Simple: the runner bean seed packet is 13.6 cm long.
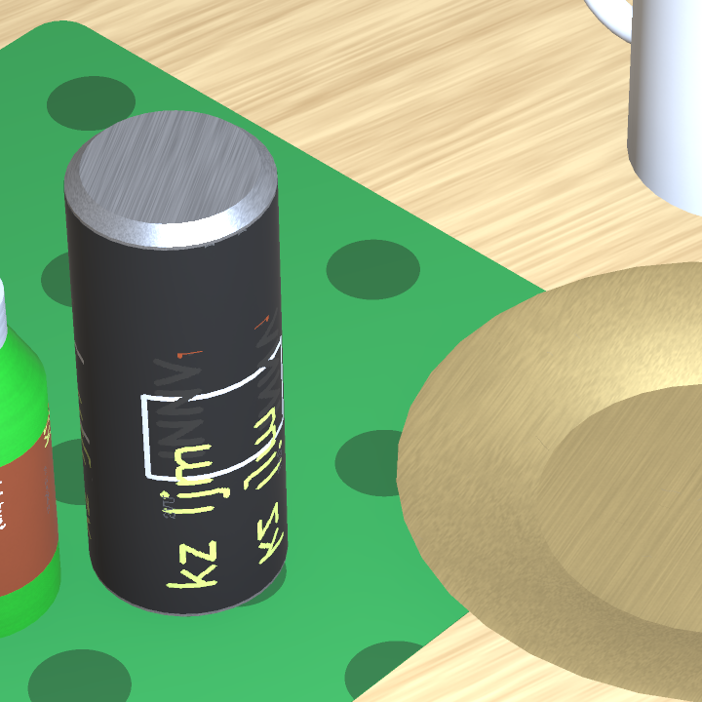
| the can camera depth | 107.4 cm |
